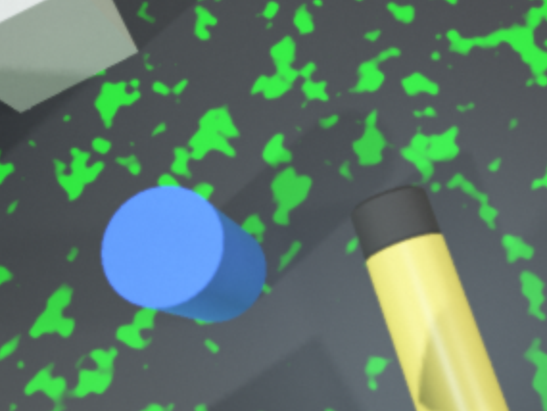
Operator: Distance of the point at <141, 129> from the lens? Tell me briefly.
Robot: Around 18.9 cm.
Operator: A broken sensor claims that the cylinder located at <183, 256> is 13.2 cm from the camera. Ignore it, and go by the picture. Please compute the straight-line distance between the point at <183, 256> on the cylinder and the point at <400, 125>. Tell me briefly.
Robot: Just about 6.5 cm.
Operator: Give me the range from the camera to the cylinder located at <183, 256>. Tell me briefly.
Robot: It's roughly 14 cm from the lens.
